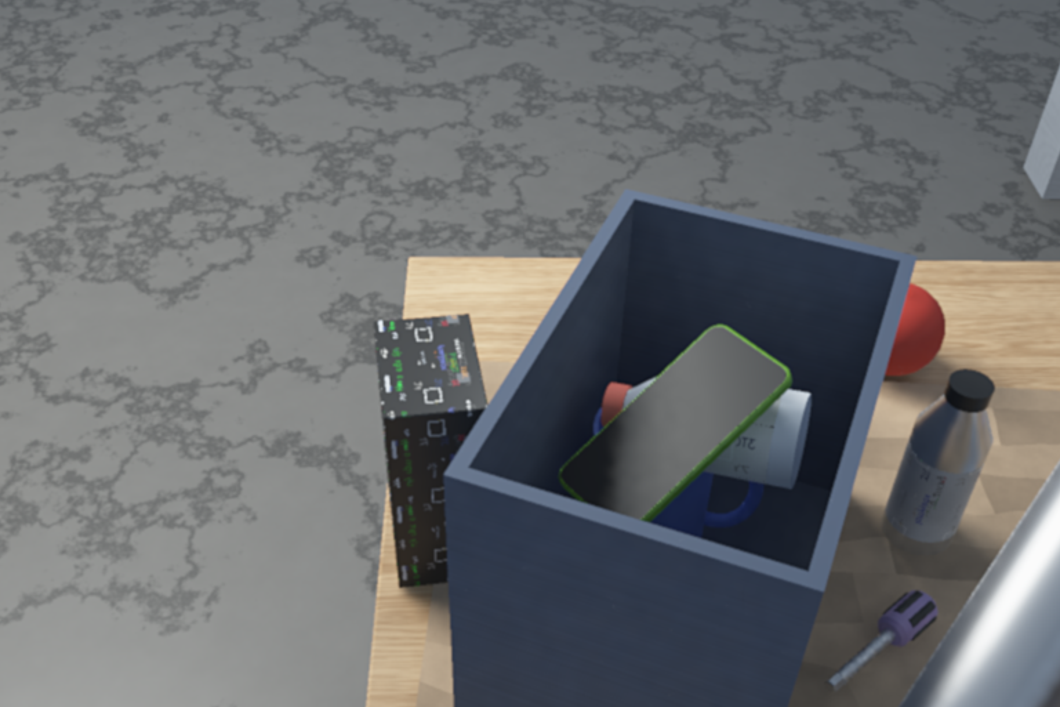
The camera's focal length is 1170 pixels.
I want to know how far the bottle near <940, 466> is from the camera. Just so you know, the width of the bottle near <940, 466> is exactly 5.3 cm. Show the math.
True size = 5.3 cm (given)
Edge pixels: (906, 447), (979, 476)
Apparent size = √((979 − 906)² + (476 − 447)²) = 79 px
Distance = focal length × true size / apparent size = 1170 × 5.3 / 79 = 78.5 cm
